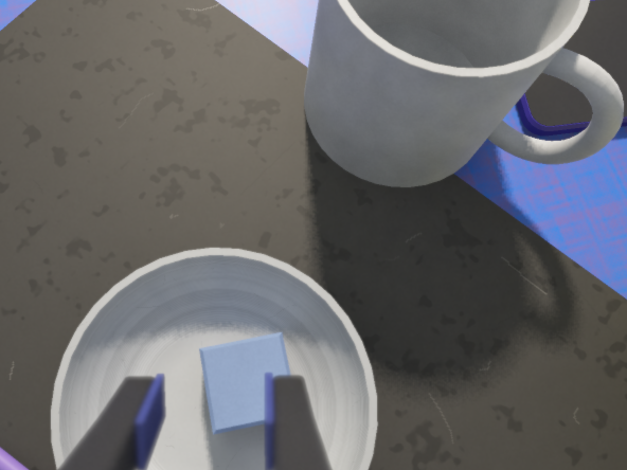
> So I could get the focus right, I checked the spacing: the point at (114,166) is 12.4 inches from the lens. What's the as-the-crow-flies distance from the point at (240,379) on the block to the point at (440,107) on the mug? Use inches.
5.6 inches
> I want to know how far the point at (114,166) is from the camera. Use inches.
12.4 inches
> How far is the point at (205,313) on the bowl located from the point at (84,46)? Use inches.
6.9 inches
